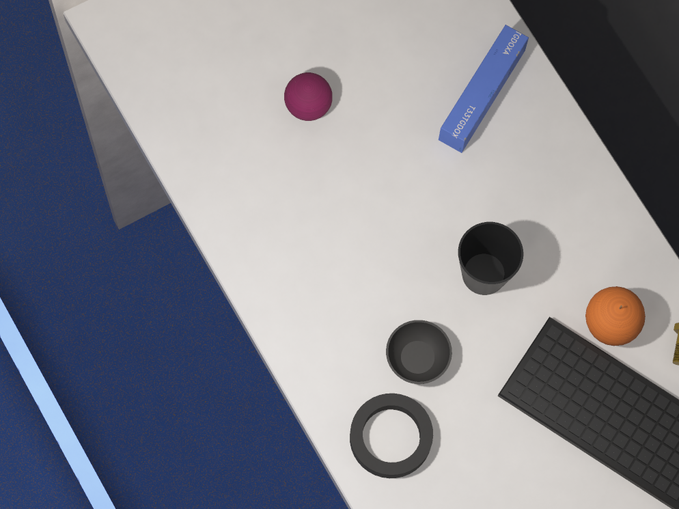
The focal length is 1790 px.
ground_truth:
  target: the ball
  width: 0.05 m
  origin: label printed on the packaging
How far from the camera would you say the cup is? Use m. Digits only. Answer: 1.89
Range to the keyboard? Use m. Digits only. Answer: 1.83
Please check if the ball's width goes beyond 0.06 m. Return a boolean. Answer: false
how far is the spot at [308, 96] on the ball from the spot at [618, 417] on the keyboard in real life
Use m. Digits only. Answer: 0.46
